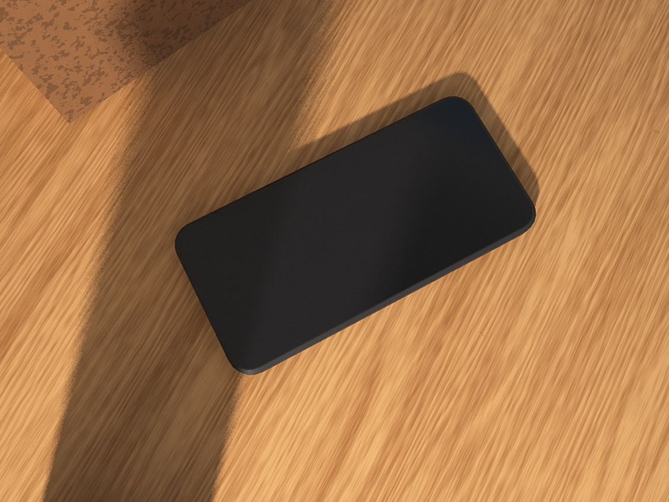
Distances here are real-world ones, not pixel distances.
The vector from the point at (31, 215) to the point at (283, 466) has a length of 15.1 centimeters.
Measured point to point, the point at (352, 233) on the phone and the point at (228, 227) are 5.2 centimeters apart.
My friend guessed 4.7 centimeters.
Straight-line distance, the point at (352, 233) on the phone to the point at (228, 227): 5.2 centimeters.
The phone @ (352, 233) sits 27.5 centimeters from the camera.
